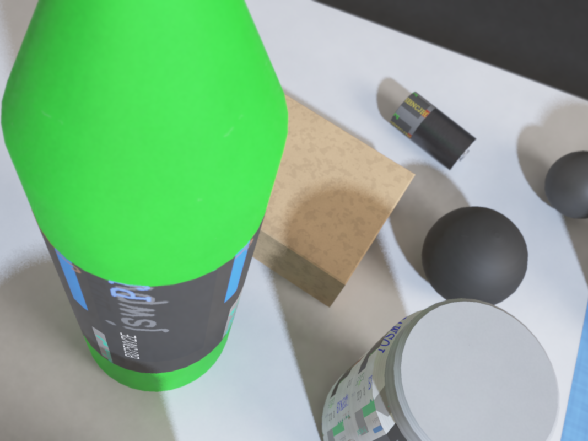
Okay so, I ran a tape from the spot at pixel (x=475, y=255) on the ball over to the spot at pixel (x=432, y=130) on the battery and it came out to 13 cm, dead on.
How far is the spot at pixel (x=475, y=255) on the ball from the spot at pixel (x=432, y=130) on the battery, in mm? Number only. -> 130
